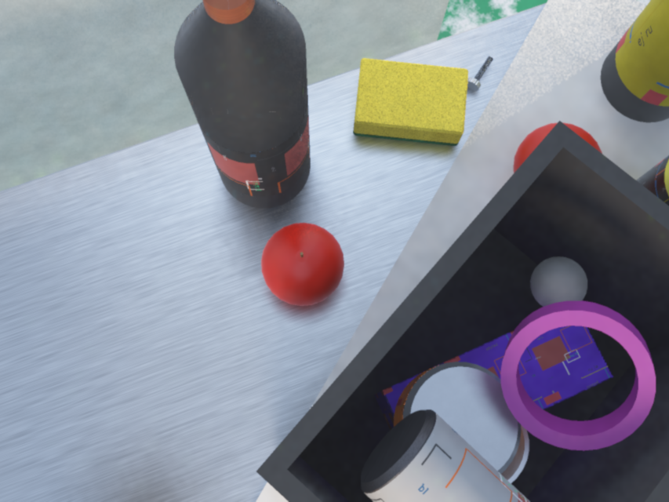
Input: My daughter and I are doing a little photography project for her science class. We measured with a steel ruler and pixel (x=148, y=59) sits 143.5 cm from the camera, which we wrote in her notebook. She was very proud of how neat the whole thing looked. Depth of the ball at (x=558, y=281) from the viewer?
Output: 78.7 cm from the camera.
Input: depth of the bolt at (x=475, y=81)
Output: It's 100.1 cm away.
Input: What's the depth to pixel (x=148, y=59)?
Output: You said it's 143.5 cm.
